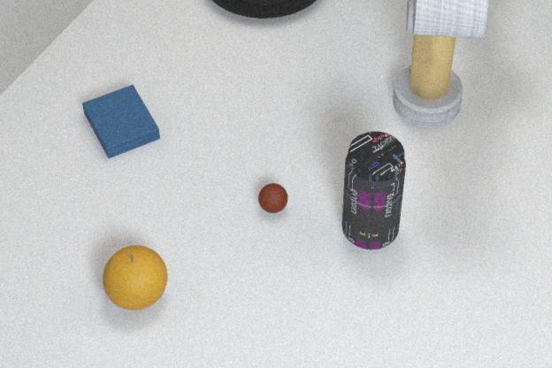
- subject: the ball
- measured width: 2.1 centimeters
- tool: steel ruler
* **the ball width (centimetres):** 2.1
